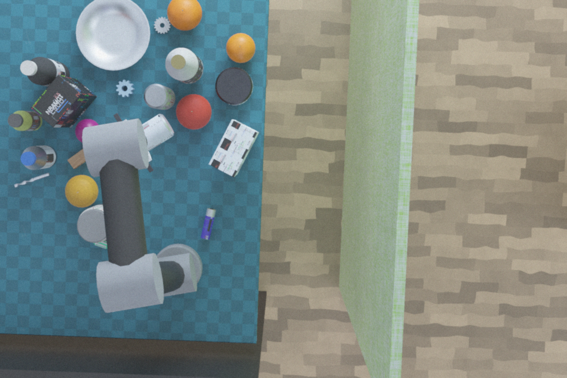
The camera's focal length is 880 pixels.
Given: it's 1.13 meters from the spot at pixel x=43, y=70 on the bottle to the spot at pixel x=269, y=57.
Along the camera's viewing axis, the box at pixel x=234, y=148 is 1.89 meters out.
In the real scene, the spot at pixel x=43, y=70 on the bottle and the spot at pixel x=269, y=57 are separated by 1.13 meters, point to point.
